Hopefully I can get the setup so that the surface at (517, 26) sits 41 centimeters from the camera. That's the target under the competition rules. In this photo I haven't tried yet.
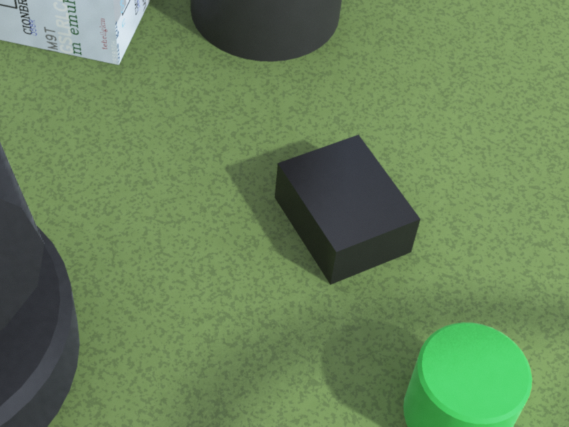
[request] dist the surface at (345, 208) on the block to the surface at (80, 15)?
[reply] I'd say 15.8 centimeters.
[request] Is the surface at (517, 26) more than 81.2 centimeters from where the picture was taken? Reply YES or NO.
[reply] NO.
